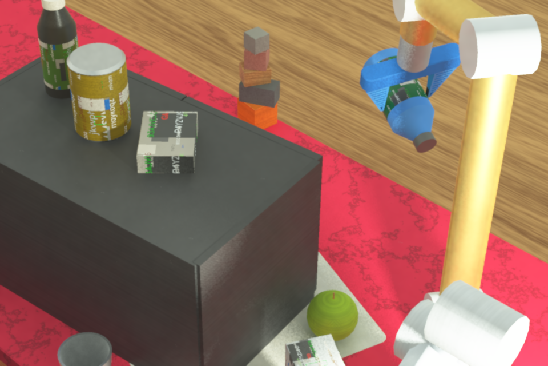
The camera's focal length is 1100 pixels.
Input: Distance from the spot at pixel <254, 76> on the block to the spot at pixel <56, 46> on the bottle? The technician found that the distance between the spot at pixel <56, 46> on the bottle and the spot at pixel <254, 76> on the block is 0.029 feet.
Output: Roughly 1.4 feet. The 0.029 feet figure must have the wrong number or unit.
